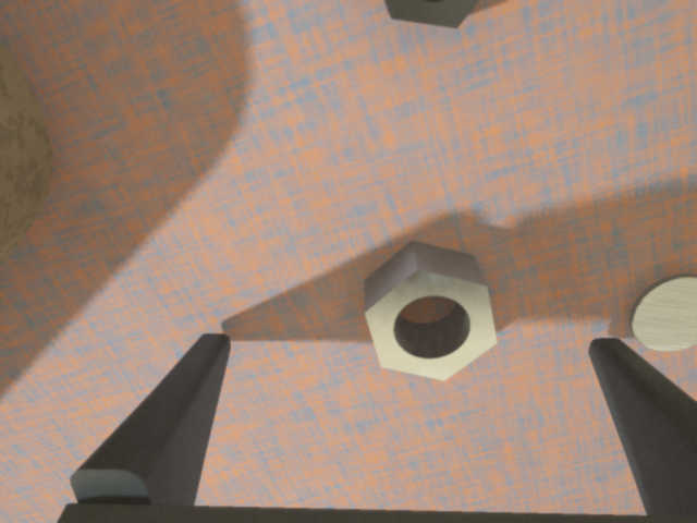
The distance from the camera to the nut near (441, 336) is 13cm.
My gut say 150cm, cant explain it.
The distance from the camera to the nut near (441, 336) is 13cm.
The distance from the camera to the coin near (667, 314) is 13cm.
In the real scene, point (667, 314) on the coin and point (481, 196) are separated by 5cm, point to point.
